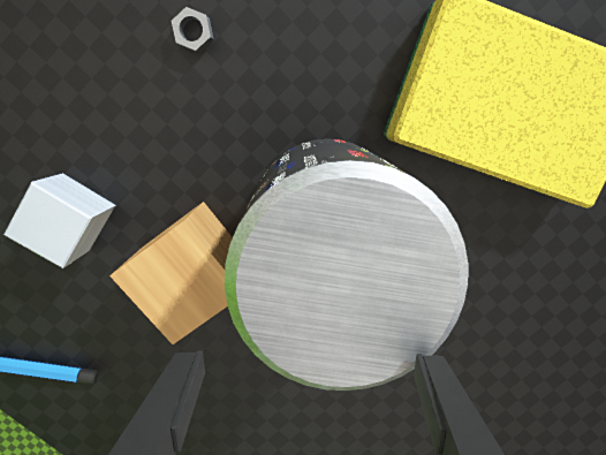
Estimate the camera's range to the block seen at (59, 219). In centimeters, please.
21

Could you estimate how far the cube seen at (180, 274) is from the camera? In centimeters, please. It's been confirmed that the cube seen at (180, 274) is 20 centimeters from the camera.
20

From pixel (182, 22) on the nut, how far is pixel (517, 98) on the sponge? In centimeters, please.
15

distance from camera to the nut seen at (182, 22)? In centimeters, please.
21

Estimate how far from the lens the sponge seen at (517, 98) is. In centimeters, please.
20

